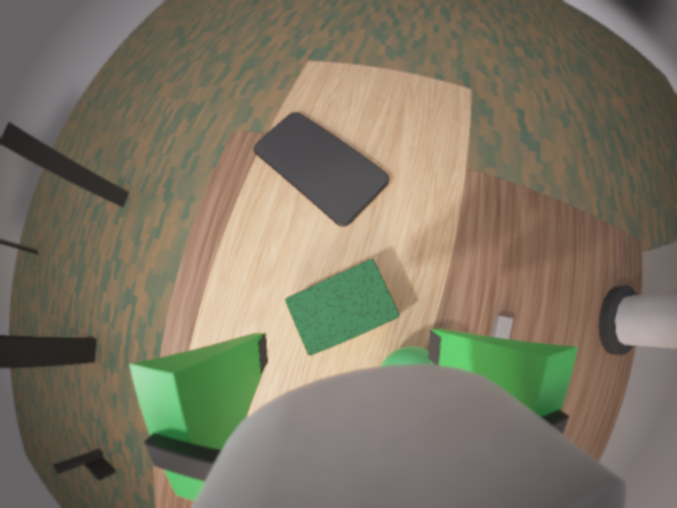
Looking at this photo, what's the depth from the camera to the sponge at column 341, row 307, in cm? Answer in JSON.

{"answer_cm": 22.5}

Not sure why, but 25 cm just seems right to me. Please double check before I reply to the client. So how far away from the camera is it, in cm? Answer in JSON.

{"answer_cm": 22.5}

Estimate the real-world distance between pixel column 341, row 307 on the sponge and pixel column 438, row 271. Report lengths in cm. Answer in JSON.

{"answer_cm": 10.1}

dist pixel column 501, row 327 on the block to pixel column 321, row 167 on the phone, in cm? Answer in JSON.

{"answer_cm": 24.9}

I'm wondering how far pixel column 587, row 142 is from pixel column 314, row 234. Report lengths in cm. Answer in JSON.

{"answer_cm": 192.2}

